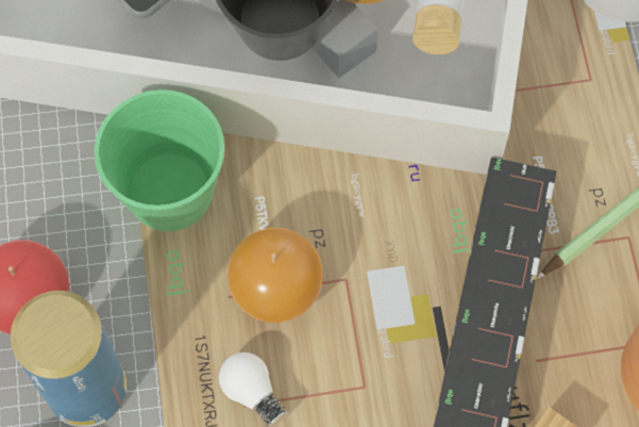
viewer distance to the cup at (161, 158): 109 centimeters.
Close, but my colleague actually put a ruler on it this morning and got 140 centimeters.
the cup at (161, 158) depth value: 140 centimeters.
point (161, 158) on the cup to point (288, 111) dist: 13 centimeters.
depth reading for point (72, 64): 133 centimeters.
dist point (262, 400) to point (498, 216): 25 centimeters.
